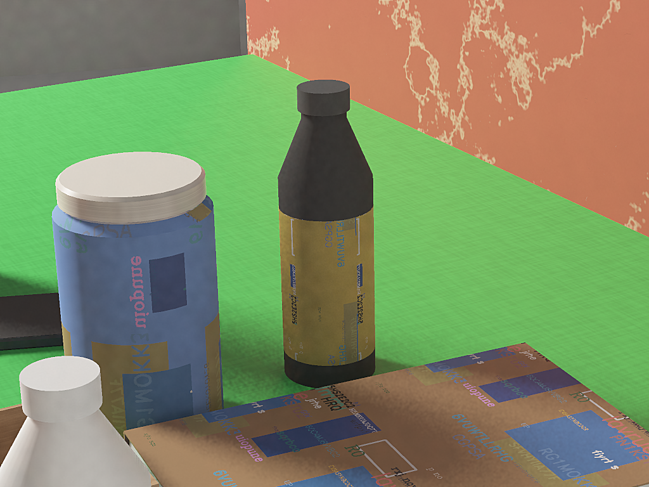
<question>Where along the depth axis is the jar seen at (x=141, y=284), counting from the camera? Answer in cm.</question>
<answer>about 80.8 cm</answer>
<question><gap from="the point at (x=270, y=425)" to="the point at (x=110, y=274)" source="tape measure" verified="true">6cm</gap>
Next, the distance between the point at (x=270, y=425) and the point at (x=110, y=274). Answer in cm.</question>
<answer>6 cm</answer>
